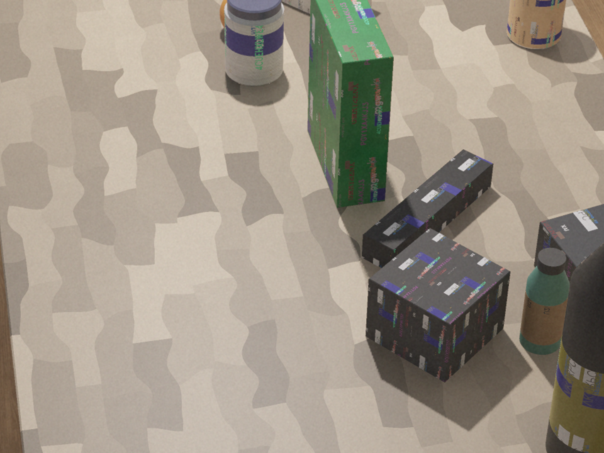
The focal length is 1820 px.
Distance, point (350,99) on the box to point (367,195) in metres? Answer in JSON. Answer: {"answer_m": 0.15}
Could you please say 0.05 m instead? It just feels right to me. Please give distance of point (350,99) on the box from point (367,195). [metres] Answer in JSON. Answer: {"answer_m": 0.15}
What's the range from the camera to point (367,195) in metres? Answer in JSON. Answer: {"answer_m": 2.2}
